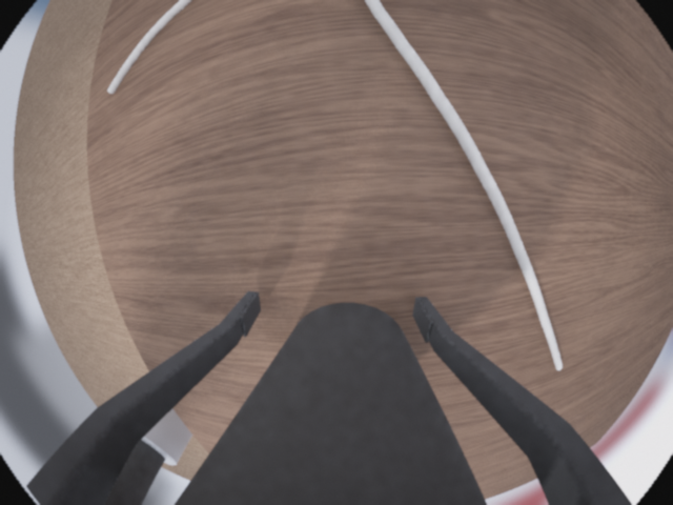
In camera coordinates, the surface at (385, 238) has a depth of 0.104 meters.
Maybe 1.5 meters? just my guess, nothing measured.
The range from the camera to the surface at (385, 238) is 0.104 meters.
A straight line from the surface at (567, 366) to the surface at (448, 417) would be 0.115 meters long.
